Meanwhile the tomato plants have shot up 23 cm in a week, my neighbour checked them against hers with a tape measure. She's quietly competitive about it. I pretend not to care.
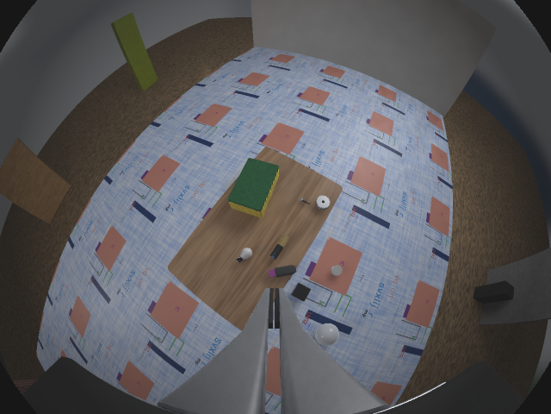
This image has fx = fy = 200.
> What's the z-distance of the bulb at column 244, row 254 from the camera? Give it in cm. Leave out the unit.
35
